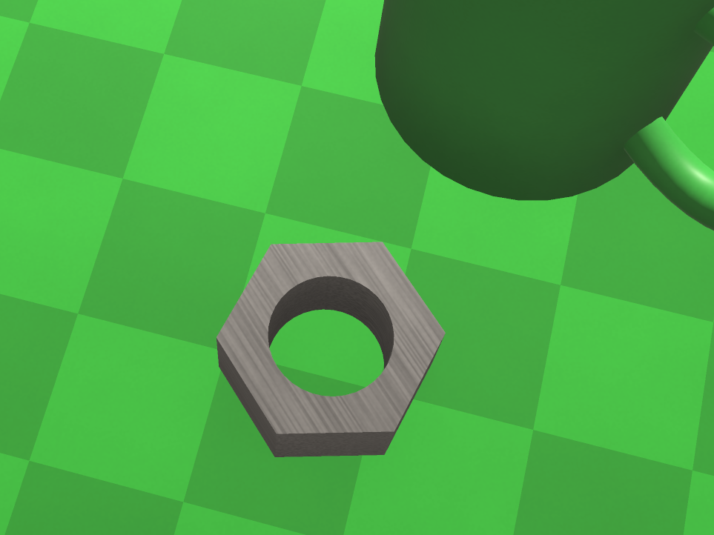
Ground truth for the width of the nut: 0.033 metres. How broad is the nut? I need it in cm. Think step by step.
Actual size ≈ 3.3 cm, as given
So the width is 3.3 cm.
